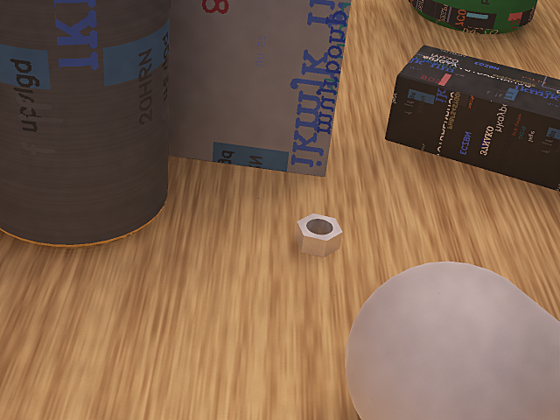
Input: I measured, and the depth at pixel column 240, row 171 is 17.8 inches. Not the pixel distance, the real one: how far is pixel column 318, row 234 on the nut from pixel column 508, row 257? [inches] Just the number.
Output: 4
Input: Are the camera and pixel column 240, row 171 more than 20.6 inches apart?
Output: No
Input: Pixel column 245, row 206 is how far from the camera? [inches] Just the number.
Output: 16.7
